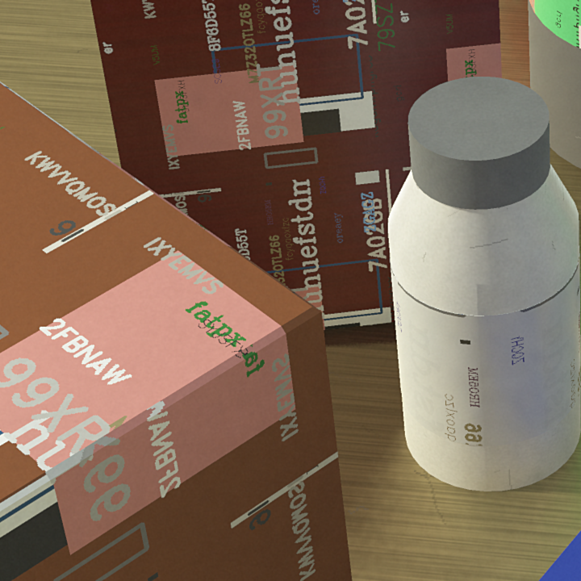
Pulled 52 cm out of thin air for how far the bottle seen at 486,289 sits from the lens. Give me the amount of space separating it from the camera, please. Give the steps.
Actual size ≈ 4.1 cm
Opposite edges: (392, 285), (579, 282)
Size in the image = √((579 - 392)² + (285 - 282)²) = 187 px
Focal length ≈ 2160 px
Depth = focal length × actual size / size in the image = 2160 × 4.1 / 187 = 47.4 cm
